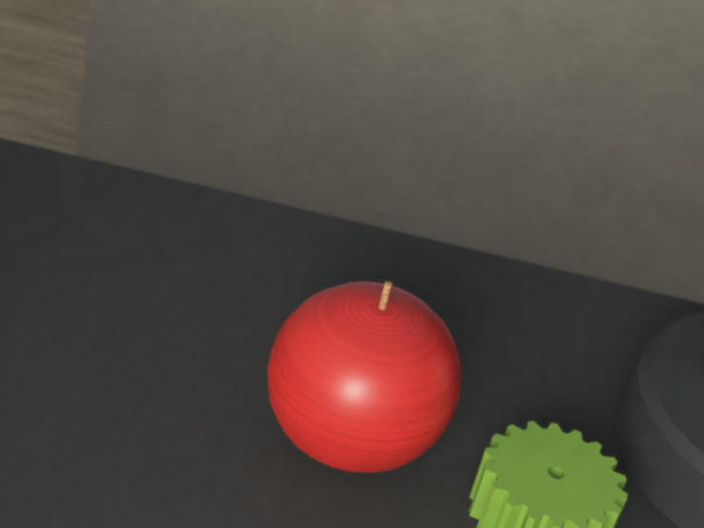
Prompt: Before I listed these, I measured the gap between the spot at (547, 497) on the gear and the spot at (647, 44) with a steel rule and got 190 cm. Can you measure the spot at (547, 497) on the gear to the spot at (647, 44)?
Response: 190 cm

